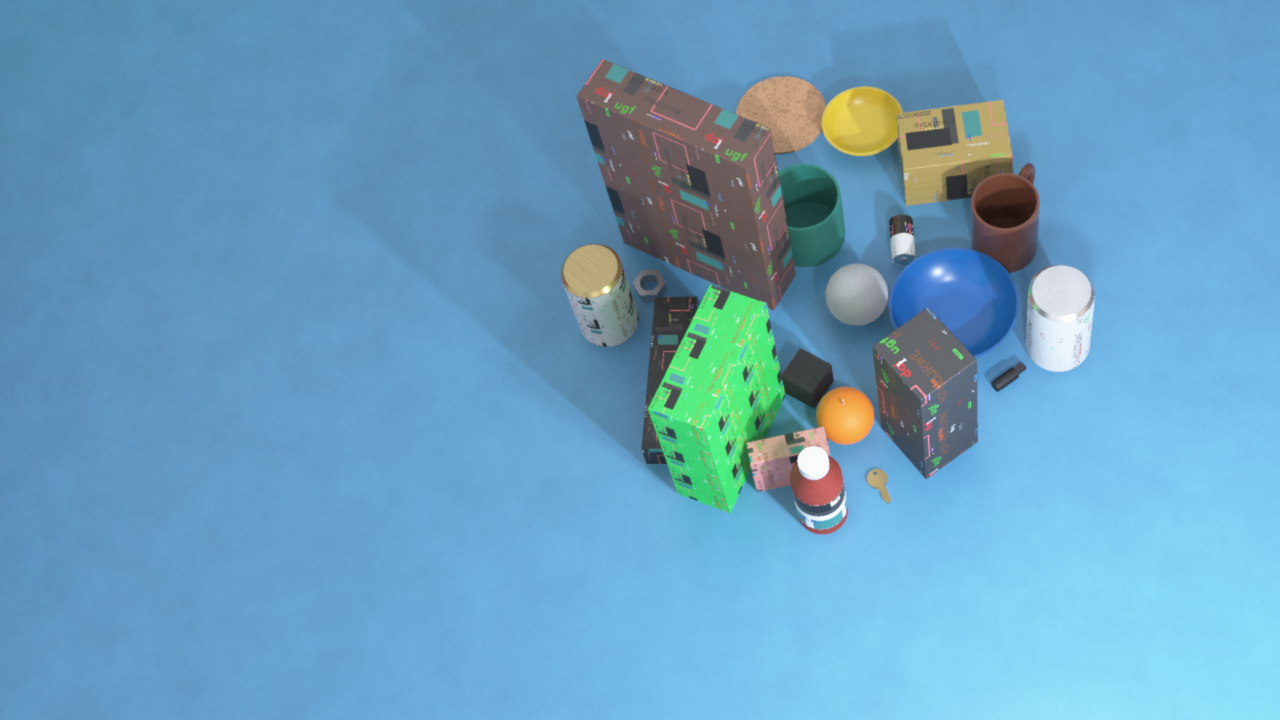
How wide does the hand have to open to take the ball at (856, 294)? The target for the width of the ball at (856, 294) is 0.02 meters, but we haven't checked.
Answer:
0.06 meters
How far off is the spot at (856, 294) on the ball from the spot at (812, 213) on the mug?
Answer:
0.16 meters
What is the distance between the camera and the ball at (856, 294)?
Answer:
2.08 meters
